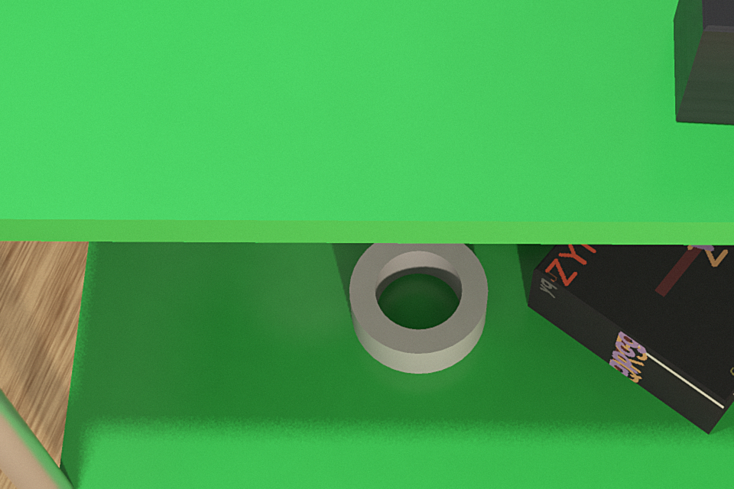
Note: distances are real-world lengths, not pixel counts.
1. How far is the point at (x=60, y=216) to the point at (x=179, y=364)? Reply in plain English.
It's about 219mm.
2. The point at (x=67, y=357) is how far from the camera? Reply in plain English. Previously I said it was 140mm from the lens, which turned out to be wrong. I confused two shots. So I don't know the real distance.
That's 764mm.
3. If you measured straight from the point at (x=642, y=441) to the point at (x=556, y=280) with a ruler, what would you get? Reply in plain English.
My estimate is 66mm.
